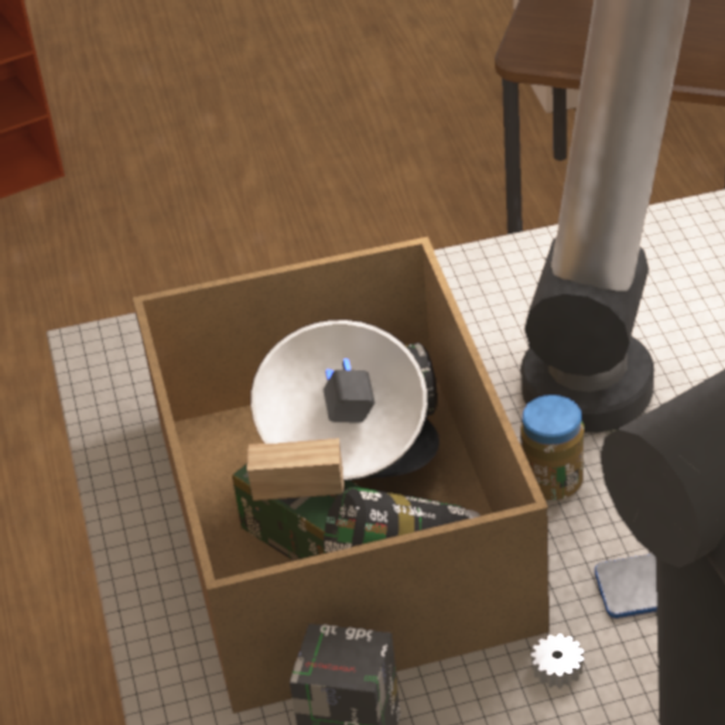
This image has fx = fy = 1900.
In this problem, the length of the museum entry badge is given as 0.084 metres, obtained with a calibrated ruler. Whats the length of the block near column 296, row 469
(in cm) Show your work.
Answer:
Depth ≈ 172.3 cm
Endpoints: (248, 472), (342, 465)
Span in pixels = √((342 − 248)² + (472 − 465)²) = 94 px
Physical span = depth × span in pixels ÷ focal length = 172.3 × 94 ÷ 1900 = 8.5 cm
